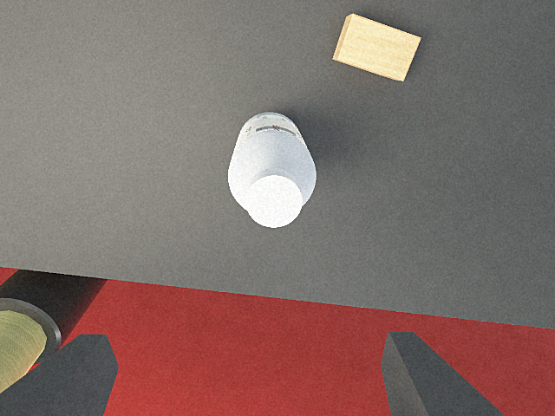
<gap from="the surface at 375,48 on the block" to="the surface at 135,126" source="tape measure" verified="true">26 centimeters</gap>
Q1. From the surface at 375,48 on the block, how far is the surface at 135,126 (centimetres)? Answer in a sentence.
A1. The segment joining the surface at 375,48 on the block and the surface at 135,126 has a length of 26 centimeters.

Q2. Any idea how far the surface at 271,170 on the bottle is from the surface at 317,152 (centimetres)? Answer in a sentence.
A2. Between the surface at 271,170 on the bottle and the surface at 317,152, the distance is 16.9 centimeters.

